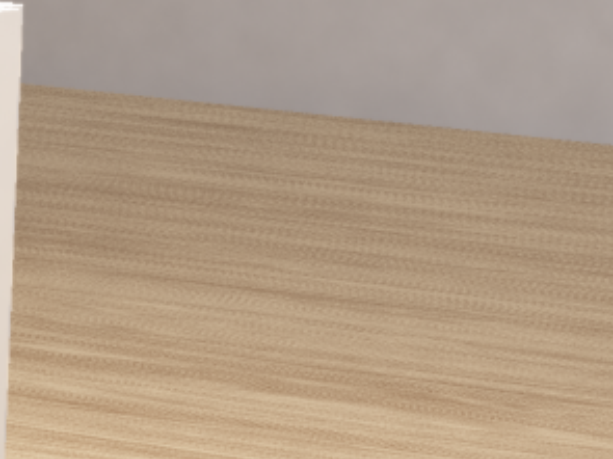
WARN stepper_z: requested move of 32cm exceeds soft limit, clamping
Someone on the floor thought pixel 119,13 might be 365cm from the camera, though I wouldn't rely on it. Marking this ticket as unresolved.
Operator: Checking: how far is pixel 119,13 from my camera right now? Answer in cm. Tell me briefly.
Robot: Roughly 404cm.
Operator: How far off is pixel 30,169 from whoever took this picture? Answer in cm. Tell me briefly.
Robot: It's about 342cm away.
